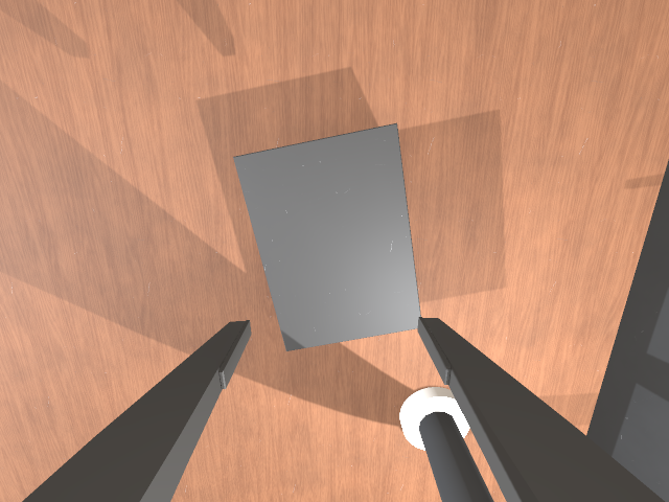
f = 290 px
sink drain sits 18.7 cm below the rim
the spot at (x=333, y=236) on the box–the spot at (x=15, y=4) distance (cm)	36.6
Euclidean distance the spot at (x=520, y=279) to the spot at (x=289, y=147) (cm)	30.5
